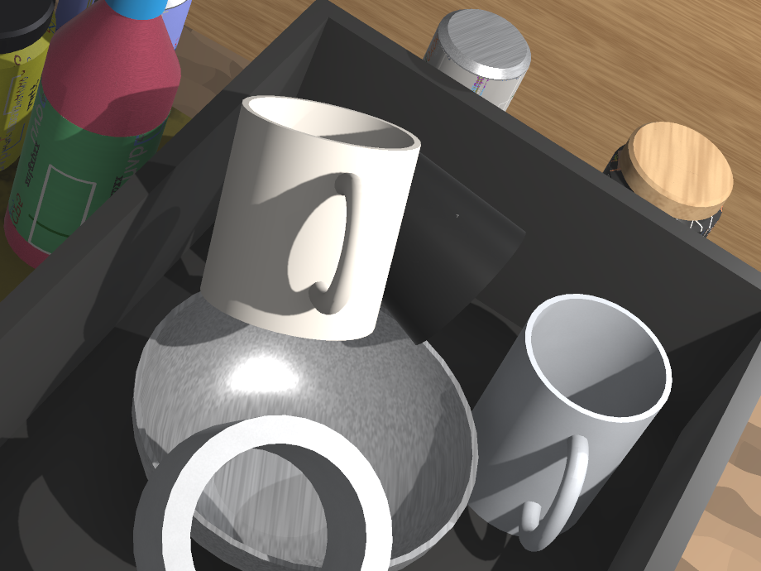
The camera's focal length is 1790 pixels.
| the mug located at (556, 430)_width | 2.9 inches |
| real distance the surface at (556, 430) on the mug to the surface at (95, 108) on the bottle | 10.4 inches |
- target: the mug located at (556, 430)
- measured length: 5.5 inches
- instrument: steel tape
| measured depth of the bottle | 35.9 inches |
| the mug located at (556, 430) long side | 5.5 inches |
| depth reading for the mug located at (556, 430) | 36.3 inches |
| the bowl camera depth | 39.2 inches |
